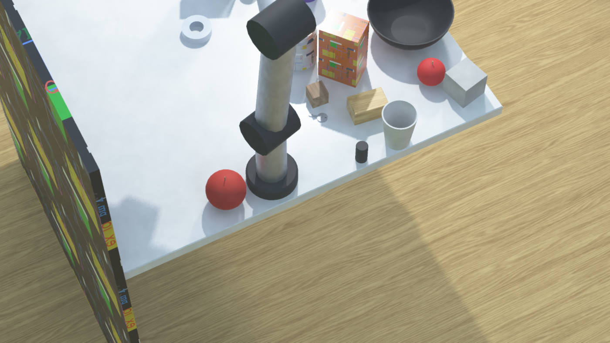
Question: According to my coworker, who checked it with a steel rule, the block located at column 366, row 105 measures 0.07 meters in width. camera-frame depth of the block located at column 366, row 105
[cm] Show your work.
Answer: Real span = 7.0 cm (given)
Edges: (348, 111), (387, 100)
Apparent span = sqrt((387 - 348)**2 + (111 - 100)**2) = 41 px
Focal length ~ 1390 px
Depth = focal length * real span / apparent span = 1390 * 7.0 / 41 = 237.3 cm
